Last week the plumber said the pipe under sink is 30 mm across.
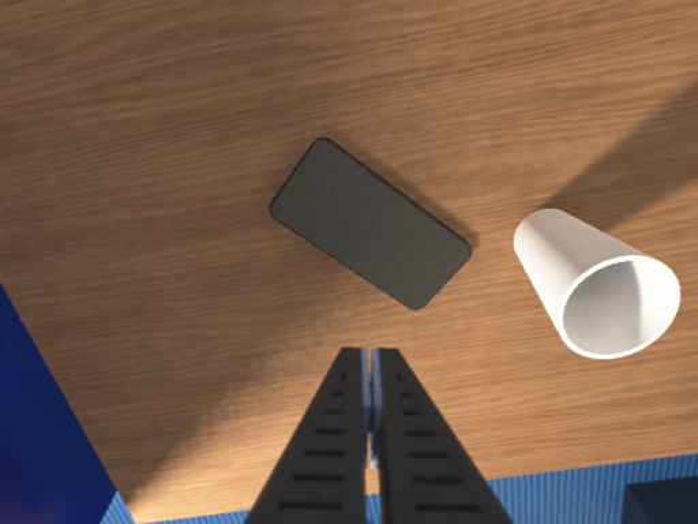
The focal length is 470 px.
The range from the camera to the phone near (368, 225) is 365 mm.
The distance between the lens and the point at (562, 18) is 311 mm.
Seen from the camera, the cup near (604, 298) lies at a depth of 328 mm.
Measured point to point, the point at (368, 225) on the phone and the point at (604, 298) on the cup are 177 mm apart.
